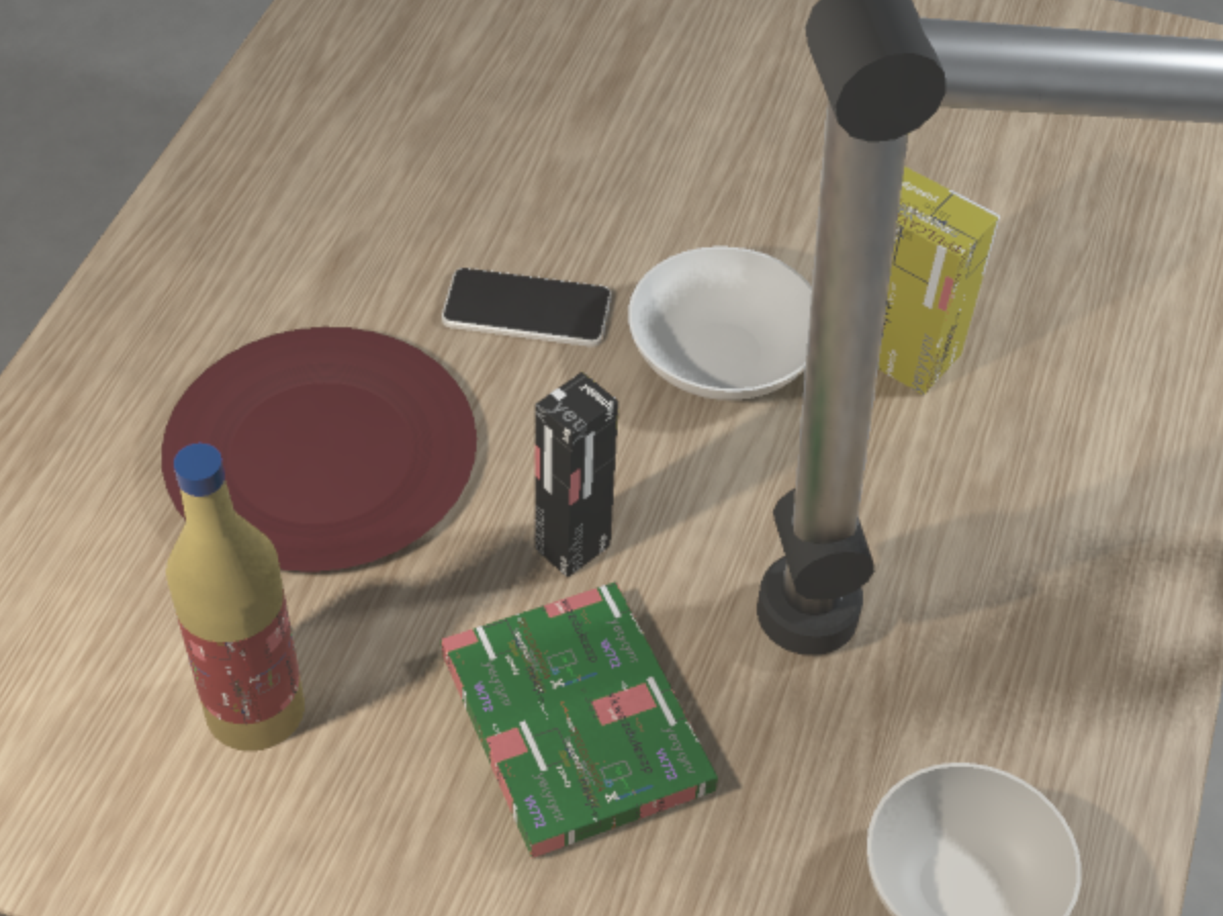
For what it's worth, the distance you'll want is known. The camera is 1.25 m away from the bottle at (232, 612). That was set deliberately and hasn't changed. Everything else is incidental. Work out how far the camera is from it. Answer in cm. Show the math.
Depth ≈ 125.0 cm (from the question)
So the depth is 125.0 cm.
